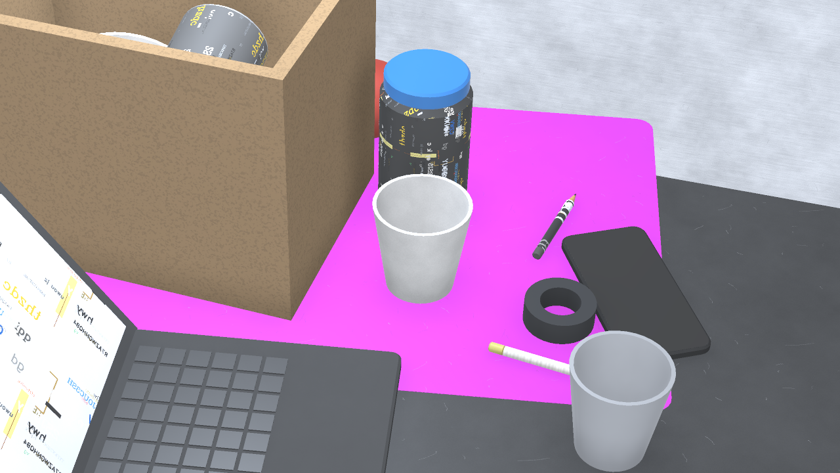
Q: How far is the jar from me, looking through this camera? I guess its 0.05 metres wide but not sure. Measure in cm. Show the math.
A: Physical size ≈ 7.3 cm
Opposite edges: (379, 118), (470, 120)
Size in pixels = √((470 − 379)² + (120 − 118)²) = 91 px
Focal length ≈ 1450 px
Distance = focal length × physical size ÷ size in pixels = 1450 × 7.3 ÷ 91 = 116.3 cm
